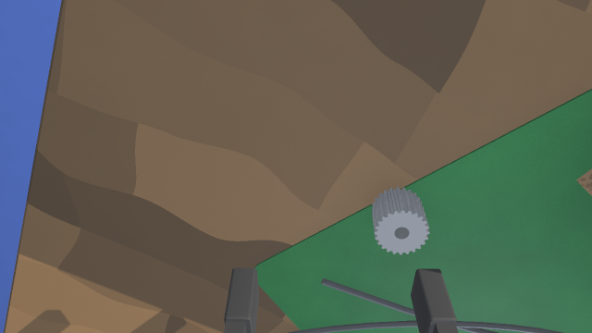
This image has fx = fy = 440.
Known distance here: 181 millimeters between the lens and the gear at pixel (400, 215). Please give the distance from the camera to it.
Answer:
181 millimeters.
